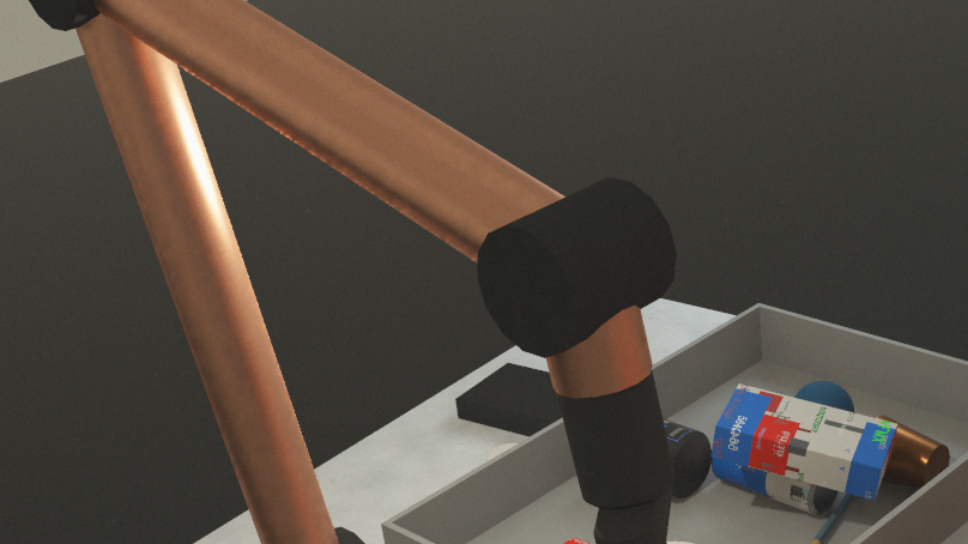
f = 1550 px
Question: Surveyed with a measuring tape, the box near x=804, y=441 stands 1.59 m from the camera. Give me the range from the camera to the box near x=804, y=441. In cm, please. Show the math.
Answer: Depth: about 159.0 cm (from the question)
No estimate is needed, so the answer is 159.0 cm.
